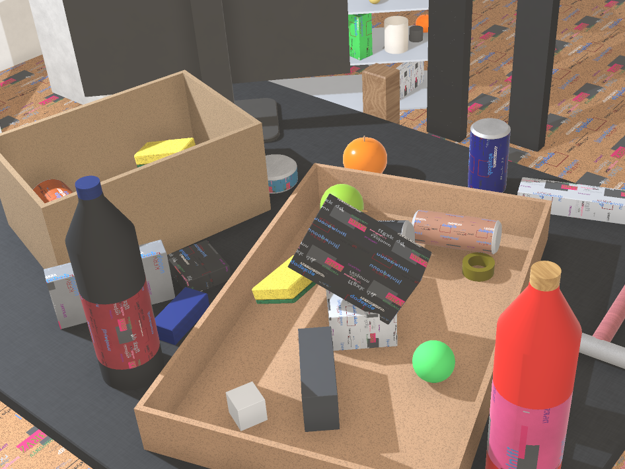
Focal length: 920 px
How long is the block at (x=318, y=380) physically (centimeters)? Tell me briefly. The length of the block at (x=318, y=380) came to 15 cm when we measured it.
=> 15 cm end to end.
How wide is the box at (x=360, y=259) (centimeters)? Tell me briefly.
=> 16.8 cm wide.
